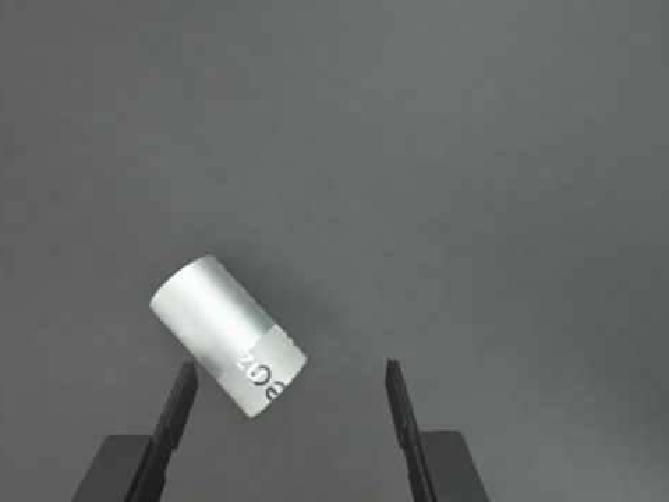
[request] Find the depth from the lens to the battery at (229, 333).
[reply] Roughly 132 mm.
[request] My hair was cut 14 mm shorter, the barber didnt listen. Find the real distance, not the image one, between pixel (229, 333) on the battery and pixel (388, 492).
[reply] Just about 106 mm.
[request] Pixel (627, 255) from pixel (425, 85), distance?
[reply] Close to 112 mm.
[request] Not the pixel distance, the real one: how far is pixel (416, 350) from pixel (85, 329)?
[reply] They're about 161 mm apart.
